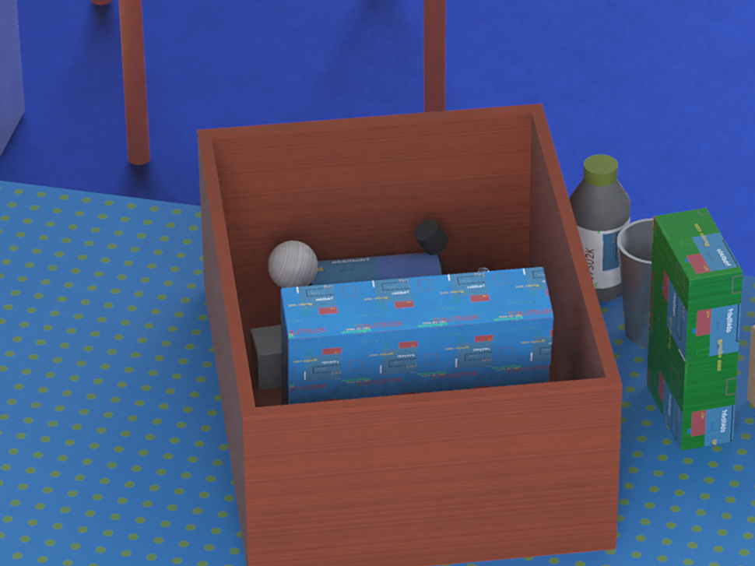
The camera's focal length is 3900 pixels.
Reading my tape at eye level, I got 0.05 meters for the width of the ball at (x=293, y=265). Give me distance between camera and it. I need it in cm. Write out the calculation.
True size ≈ 5.0 cm (your figure)
Endpoints: (268, 264), (317, 264)
Apparent size = 317 − 268 = 49 px
Depth = focal length × true size ÷ apparent size = 3900 × 5.0 ÷ 49 = 398.0 cm
